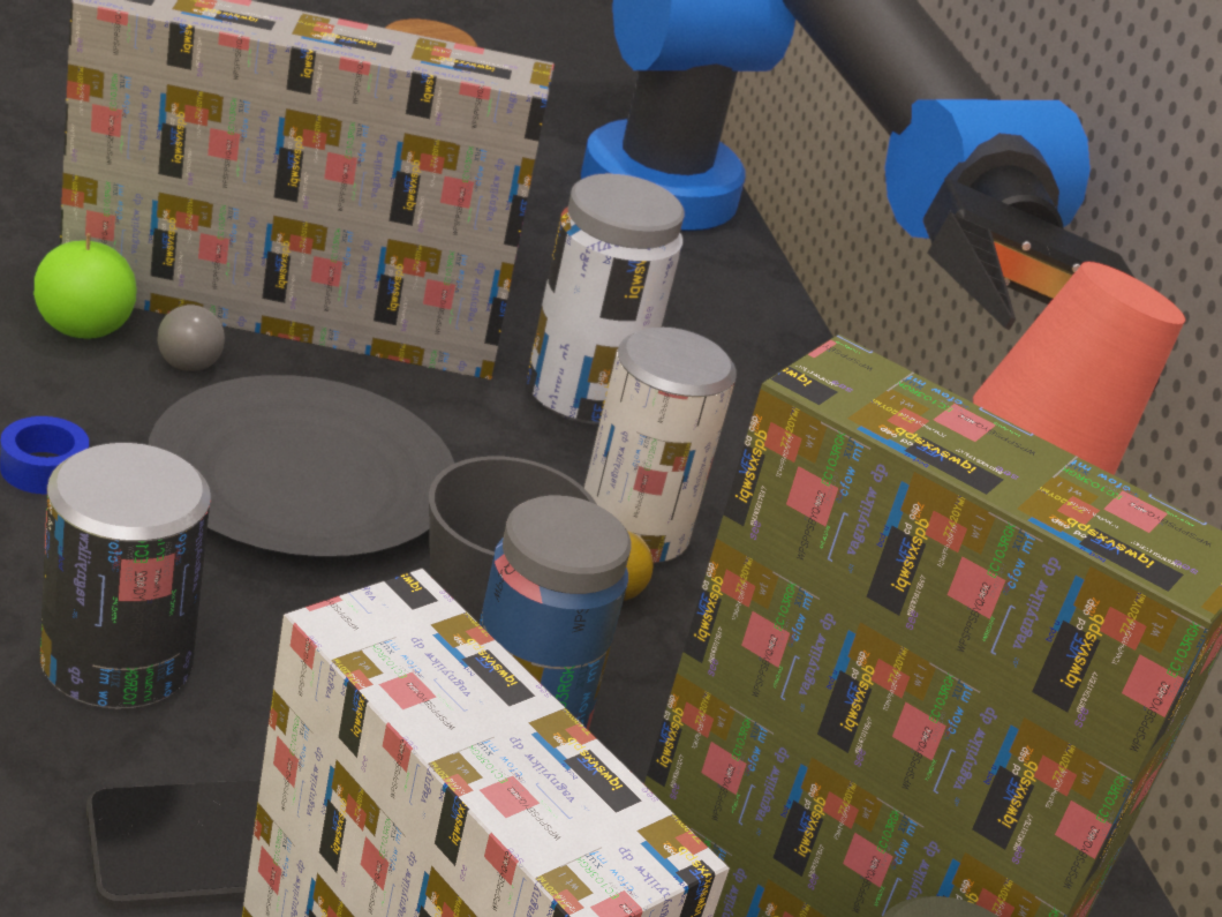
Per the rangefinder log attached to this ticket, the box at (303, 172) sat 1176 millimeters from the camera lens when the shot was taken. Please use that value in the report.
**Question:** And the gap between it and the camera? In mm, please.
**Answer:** 1176 millimeters.

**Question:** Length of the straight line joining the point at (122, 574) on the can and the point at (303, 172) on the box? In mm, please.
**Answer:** Approx. 368 millimeters.

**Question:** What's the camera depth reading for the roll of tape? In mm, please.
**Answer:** Approx. 1096 millimeters.

